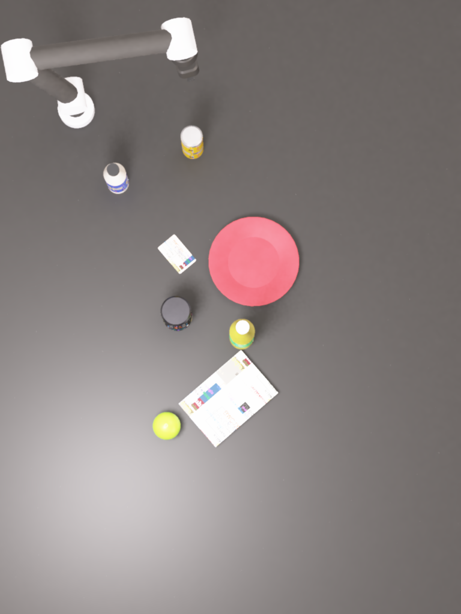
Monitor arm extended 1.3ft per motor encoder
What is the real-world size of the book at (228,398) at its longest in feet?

0.7ft.

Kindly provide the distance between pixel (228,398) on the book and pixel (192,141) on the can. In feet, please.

2.1ft.

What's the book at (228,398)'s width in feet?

0.4ft.

